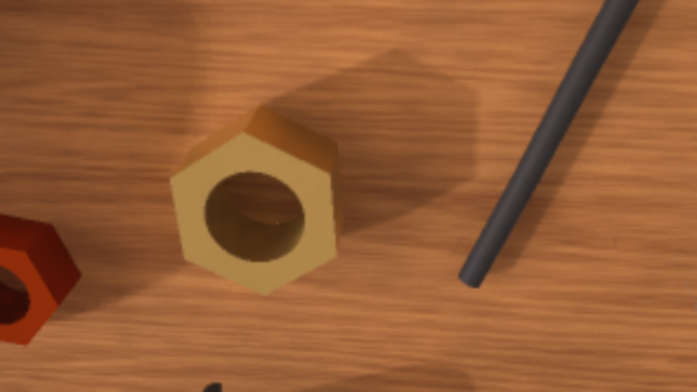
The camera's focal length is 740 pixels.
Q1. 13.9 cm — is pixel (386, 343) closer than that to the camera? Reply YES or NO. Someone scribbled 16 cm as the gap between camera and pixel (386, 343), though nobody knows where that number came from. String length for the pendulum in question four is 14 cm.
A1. NO.

